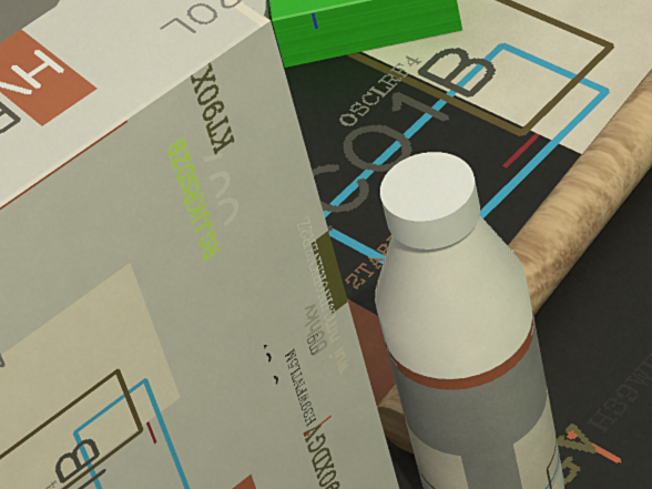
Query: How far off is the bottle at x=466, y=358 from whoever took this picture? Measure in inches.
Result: Roughly 28.3in
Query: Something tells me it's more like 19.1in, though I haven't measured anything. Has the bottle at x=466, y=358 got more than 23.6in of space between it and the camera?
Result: Yes
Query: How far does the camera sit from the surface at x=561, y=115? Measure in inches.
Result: Roughly 36.9in
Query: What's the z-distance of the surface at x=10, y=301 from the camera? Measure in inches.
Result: Roughly 22.3in
